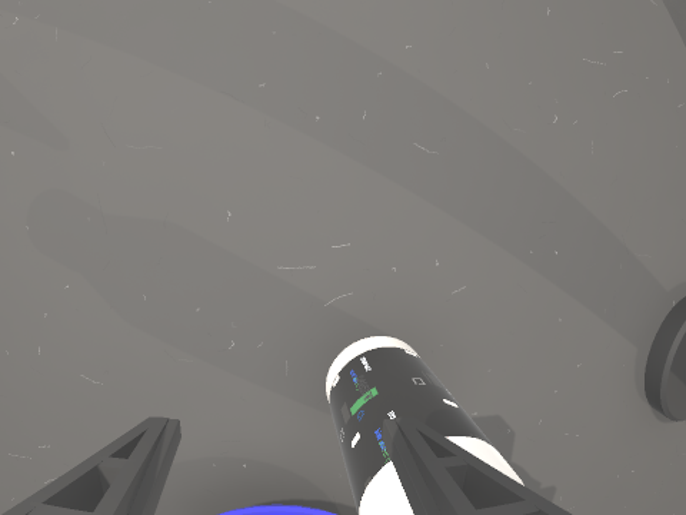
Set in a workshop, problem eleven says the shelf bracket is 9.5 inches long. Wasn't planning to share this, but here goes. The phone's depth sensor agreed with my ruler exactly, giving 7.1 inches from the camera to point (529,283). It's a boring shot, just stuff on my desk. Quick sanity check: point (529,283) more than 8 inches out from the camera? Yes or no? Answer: No
